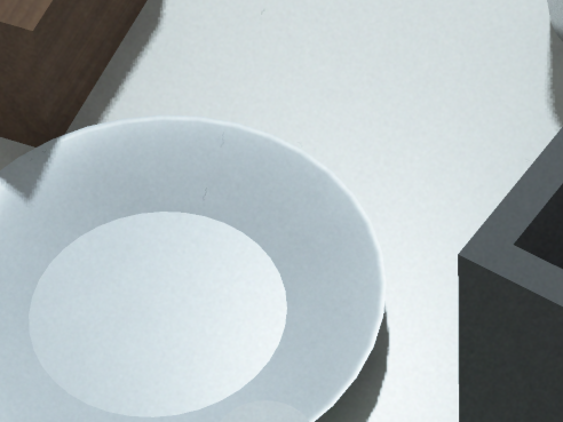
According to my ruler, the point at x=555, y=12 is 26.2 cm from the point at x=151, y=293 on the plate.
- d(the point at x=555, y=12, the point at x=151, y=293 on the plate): 26.2 cm.
